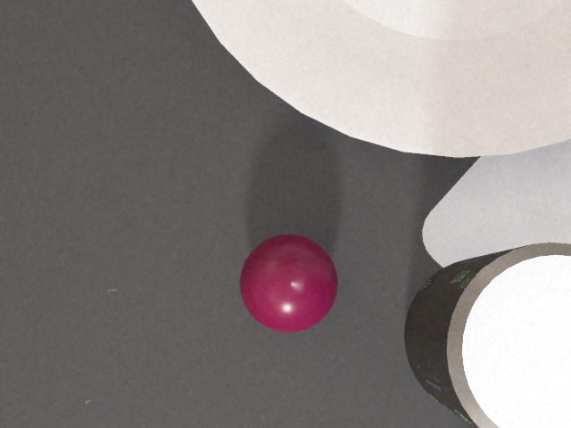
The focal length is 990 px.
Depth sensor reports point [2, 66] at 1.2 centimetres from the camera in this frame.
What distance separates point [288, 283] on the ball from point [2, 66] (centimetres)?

approx. 16.1 centimetres

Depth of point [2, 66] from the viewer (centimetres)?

It looks closer to 43.1 centimetres, so I'd double-check that 1.2 centimetres.

